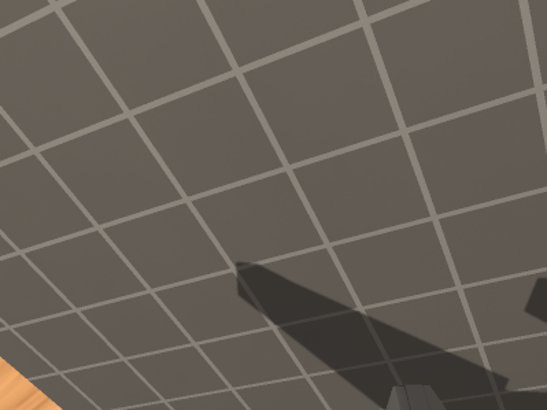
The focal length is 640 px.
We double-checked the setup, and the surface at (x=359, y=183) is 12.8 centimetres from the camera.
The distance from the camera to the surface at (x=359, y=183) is 12.8 centimetres.
